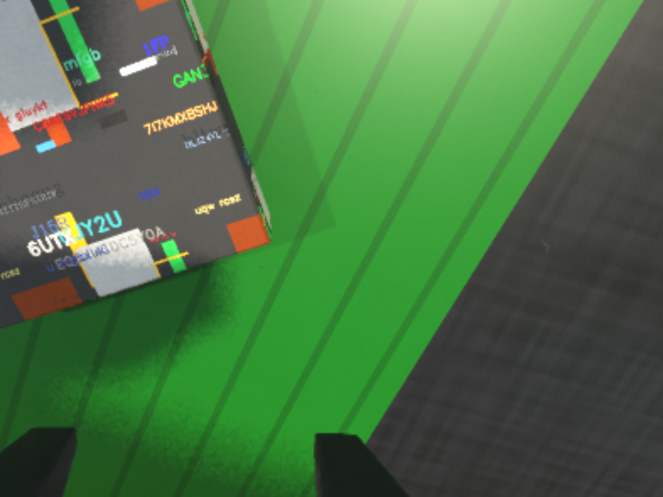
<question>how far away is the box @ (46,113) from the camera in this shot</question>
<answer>Roughly 168 millimetres from the viewpoint.</answer>
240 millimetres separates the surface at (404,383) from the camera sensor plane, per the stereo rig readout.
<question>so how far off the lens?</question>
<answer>The depth is 240 millimetres.</answer>
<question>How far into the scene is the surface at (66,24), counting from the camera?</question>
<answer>That's 160 millimetres.</answer>
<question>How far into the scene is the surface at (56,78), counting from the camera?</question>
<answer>It's 165 millimetres away.</answer>
